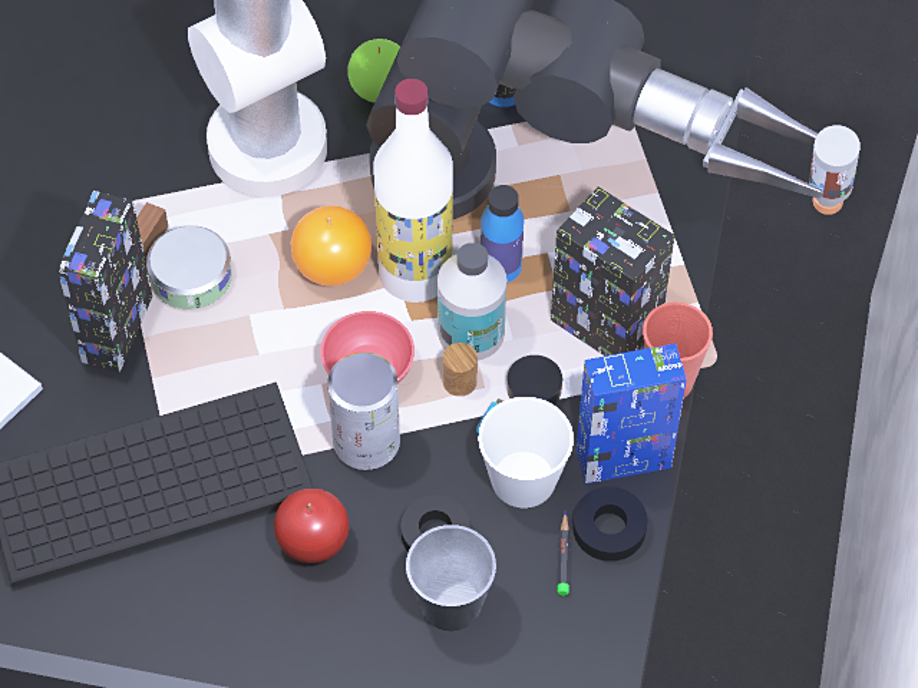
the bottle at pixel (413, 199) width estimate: 0.07 metres.
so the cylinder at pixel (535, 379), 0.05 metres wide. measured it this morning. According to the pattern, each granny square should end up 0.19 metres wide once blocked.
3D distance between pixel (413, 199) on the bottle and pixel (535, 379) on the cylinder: 0.21 metres.
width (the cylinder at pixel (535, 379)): 0.05 metres.
